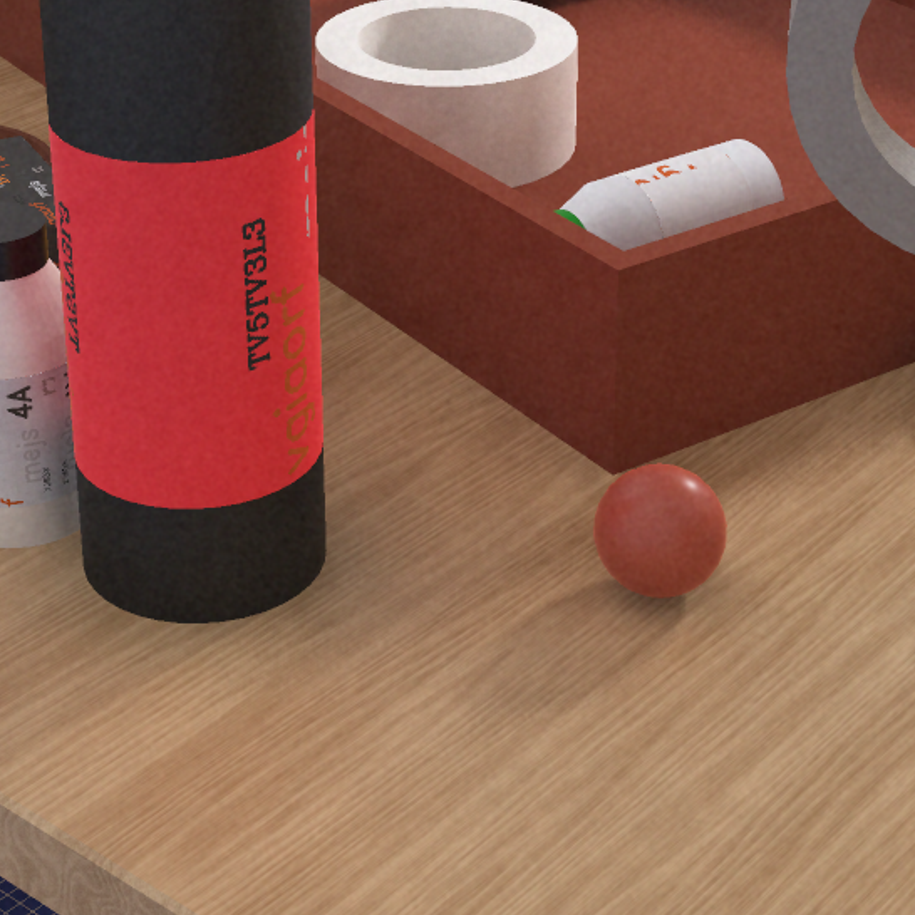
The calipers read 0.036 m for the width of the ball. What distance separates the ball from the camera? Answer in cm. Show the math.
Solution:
Actual size = 3.6 cm (your figure)
Endpoints: (594, 531), (726, 531)
Size in the image = 726 - 594 = 132 px
Focal length ≈ 2420 px
Distance from the camera = focal length · actual size / size in the image = 2420 · 3.6 / 132 = 66.0 cm
